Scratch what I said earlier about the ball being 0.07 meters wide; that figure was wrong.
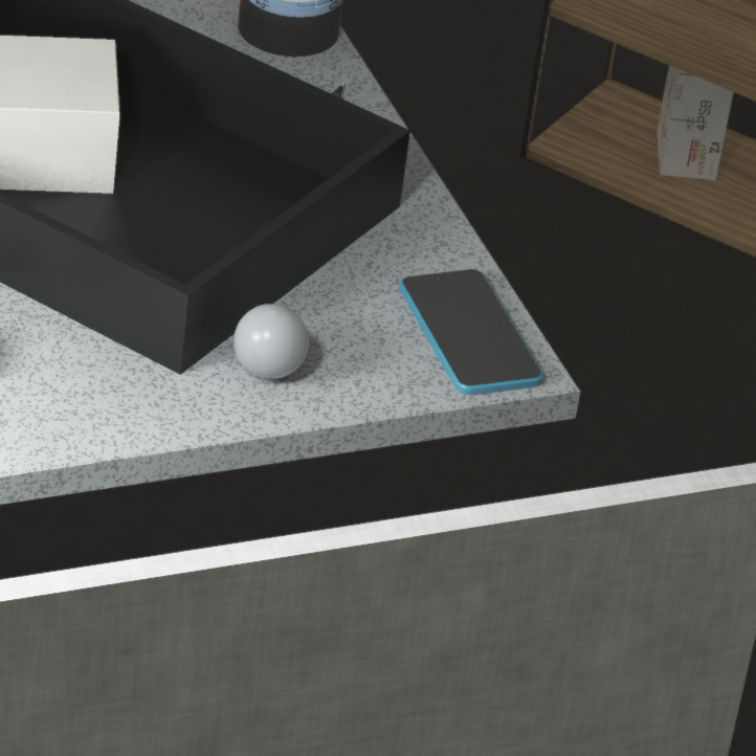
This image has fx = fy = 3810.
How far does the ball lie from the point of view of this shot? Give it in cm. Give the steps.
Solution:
True size ≈ 5.5 cm
Endpoints: (245, 367), (296, 315)
Apparent size = √((296 - 245)² + (367 - 315)²) = 73 px
Distance from the camera = focal length × true size / apparent size = 3810 × 5.5 / 73 = 287.1 cm
